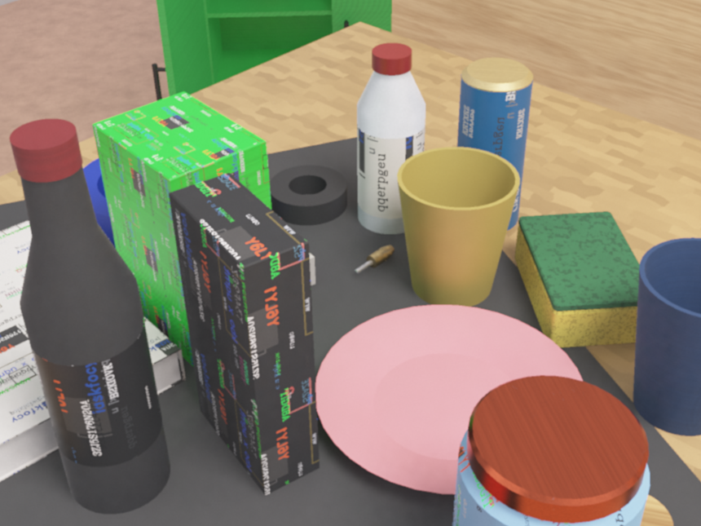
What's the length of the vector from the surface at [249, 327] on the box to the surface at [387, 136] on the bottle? 284 mm
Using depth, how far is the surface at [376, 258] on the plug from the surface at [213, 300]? 240 mm
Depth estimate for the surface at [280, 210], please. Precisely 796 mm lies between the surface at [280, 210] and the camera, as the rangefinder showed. 796 mm
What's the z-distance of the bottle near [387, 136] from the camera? 731 mm
